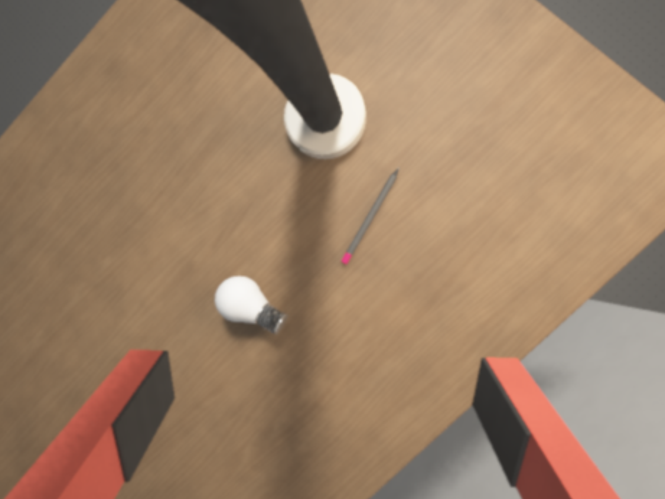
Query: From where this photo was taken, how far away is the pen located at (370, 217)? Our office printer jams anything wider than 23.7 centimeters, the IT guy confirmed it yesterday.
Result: Seen from the camera, the pen located at (370, 217) lies at a depth of 40.4 centimeters.
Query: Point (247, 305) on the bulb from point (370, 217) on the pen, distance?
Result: Measured point to point, point (247, 305) on the bulb and point (370, 217) on the pen are 16 centimeters apart.
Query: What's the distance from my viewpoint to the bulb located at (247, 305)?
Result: The depth of the bulb located at (247, 305) is 39 centimeters.
